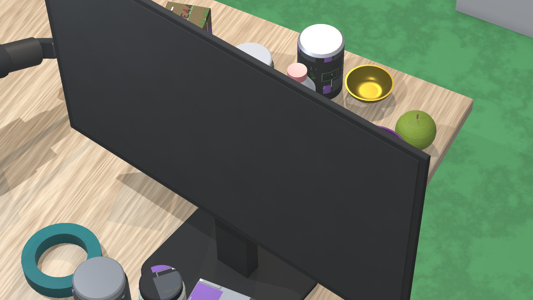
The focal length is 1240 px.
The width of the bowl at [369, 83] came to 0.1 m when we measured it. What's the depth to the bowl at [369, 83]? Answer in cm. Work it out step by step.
Physical span ≈ 10.0 cm, as given
Edges: (345, 83), (393, 83)
Span in the image = 393 - 345 = 48 px
Distance = focal length × physical span / span in the image = 1240 × 10.0 / 48 = 258.3 cm
